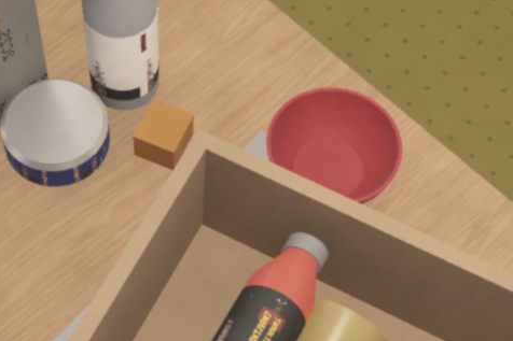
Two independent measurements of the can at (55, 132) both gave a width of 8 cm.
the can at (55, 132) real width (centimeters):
8
